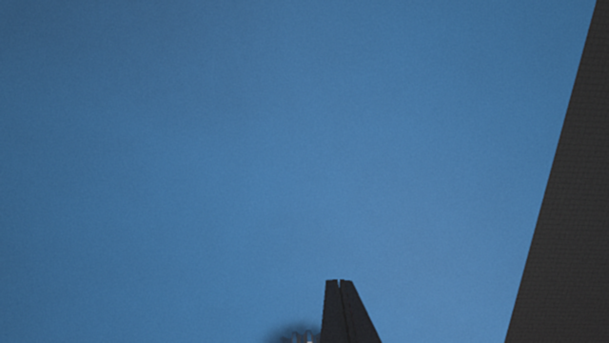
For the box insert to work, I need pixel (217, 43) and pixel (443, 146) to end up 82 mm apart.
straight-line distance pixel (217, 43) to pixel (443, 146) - 149 mm
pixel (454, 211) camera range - 216 mm
